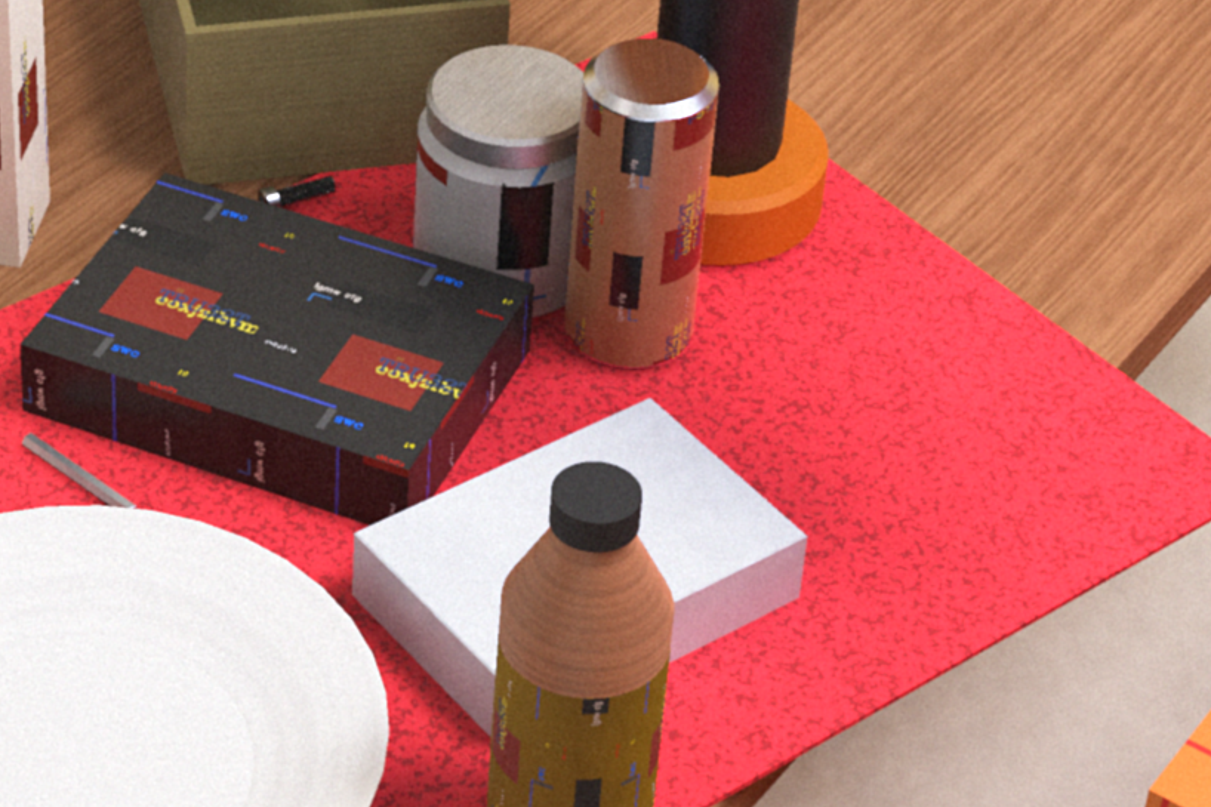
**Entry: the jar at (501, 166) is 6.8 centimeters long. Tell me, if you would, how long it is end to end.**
6.8 centimeters, as you mentioned.

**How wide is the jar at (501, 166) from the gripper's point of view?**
4.8 centimeters wide.

